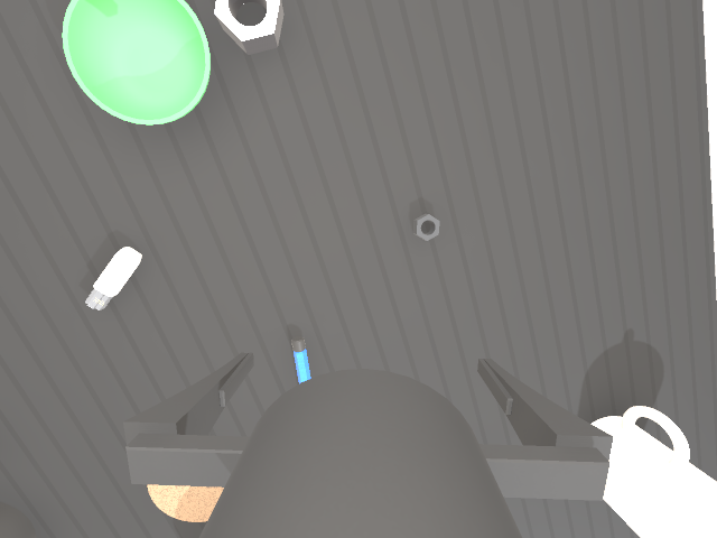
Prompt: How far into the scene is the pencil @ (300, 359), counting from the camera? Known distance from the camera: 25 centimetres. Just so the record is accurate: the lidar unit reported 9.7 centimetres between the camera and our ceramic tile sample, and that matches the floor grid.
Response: 25 centimetres

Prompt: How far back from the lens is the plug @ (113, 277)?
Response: 21.9 centimetres

